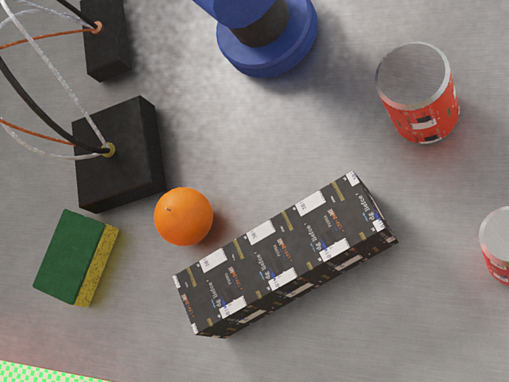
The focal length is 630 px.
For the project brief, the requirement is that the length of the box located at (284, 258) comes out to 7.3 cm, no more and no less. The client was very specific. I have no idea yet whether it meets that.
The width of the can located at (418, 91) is 7.2 cm.
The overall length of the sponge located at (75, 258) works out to 11.1 cm.
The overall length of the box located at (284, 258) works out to 23.6 cm.
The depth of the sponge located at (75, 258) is 81.5 cm.
